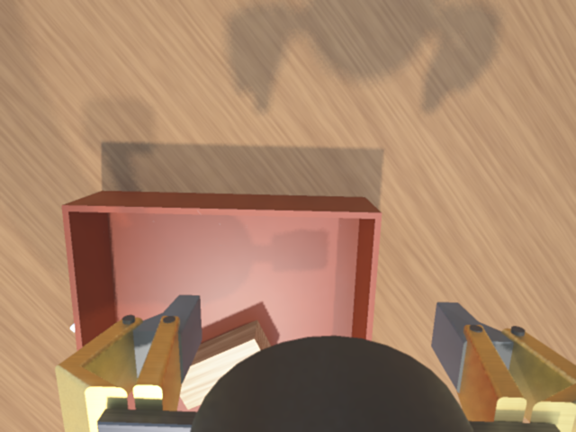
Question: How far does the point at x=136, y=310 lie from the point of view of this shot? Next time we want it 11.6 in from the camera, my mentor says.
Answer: Seen from the camera, the point at x=136, y=310 lies at a depth of 13.3 in.

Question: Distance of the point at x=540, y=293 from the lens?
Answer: The distance between the lens and the point at x=540, y=293 is 13.3 in.

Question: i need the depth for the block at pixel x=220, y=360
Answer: Along the camera's viewing axis, the block at pixel x=220, y=360 is 12.3 in out.

